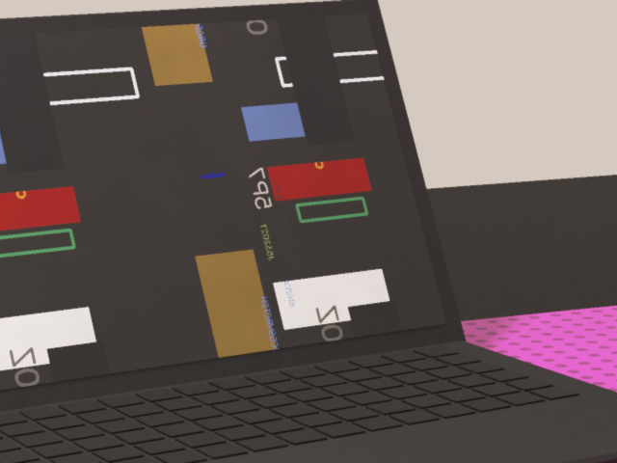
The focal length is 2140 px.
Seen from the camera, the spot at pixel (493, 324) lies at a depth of 116 cm.
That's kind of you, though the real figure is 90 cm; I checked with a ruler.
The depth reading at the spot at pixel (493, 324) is 90 cm.
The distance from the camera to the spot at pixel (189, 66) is 81 cm.
